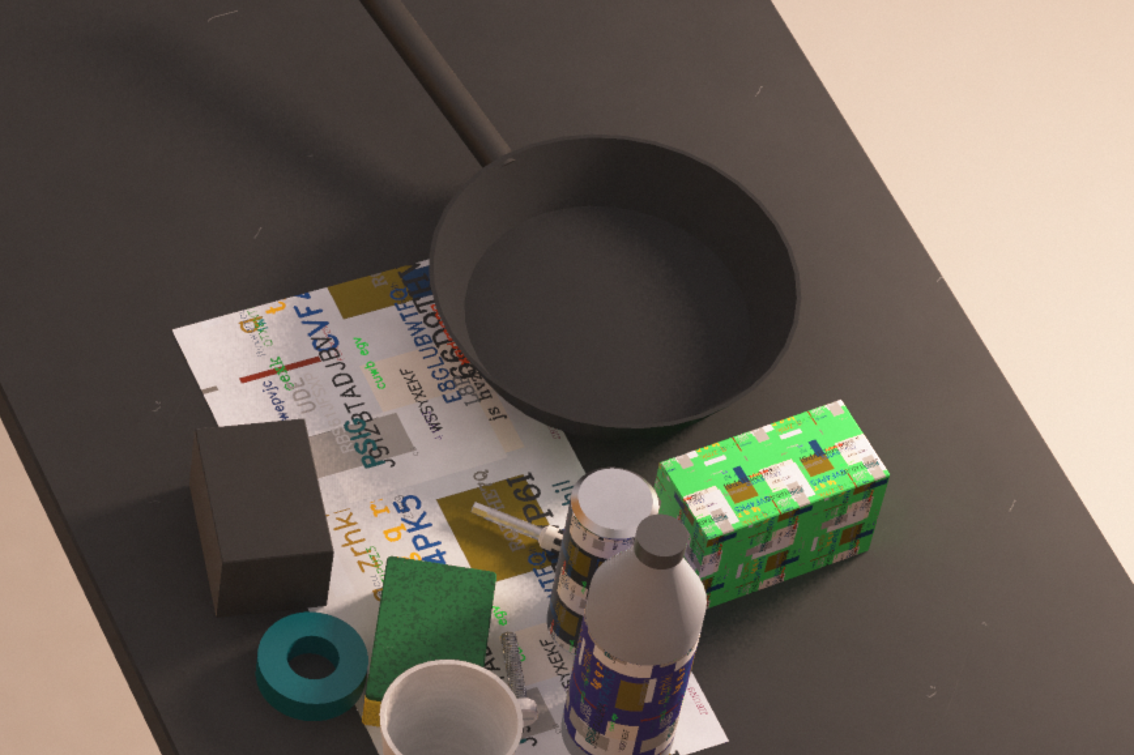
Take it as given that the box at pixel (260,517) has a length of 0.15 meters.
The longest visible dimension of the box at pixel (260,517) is 0.15 meters.
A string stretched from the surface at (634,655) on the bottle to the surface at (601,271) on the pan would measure 0.53 meters.
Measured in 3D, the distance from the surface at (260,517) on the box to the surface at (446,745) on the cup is 0.23 meters.
